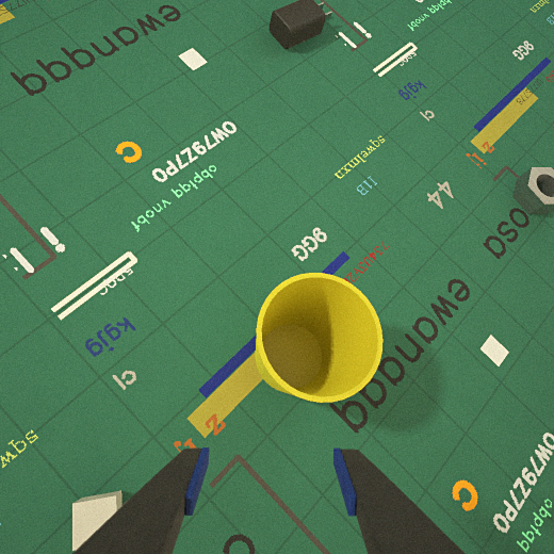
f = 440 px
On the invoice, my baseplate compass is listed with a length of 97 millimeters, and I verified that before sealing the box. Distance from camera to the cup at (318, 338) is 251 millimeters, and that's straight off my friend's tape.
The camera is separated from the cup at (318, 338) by 251 millimeters.
